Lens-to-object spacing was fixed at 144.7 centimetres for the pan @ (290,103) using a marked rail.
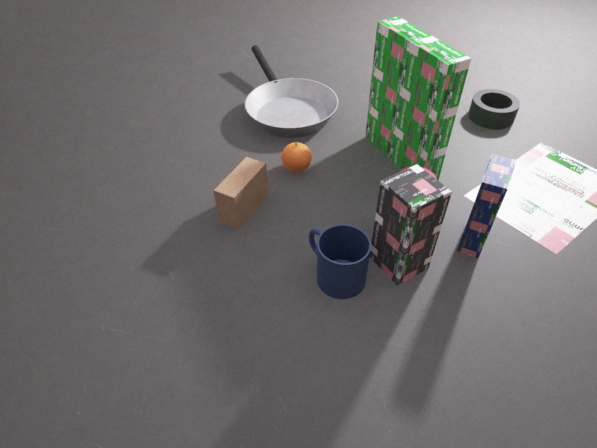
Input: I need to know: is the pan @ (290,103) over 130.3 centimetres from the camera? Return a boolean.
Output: true
